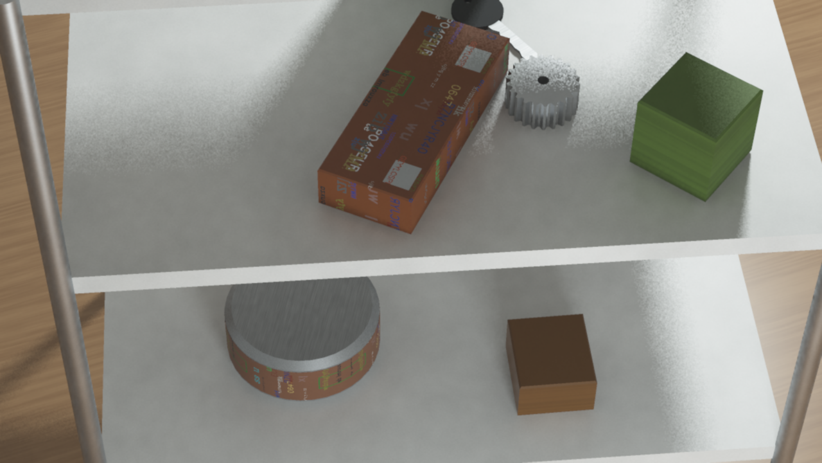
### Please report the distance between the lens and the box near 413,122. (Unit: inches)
Approx. 37.2 inches.

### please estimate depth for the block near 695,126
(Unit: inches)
Approx. 36.1 inches.

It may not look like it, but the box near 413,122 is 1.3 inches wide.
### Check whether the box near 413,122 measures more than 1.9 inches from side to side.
No.

